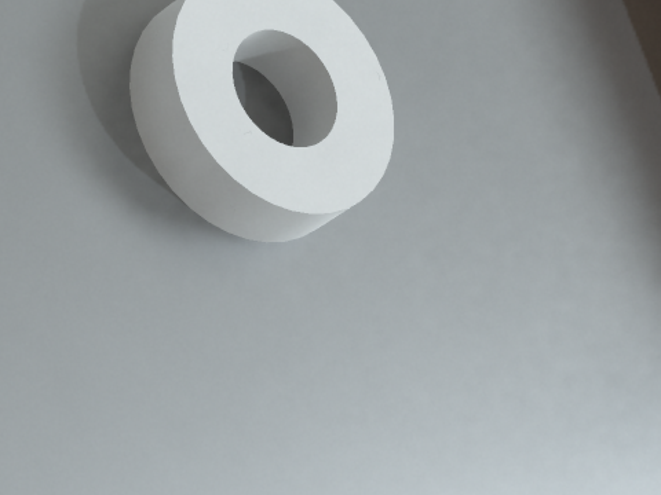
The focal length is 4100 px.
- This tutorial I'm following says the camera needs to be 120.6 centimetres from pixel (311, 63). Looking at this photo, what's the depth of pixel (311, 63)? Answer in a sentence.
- Pixel (311, 63) sits about 103.2 centimetres away.
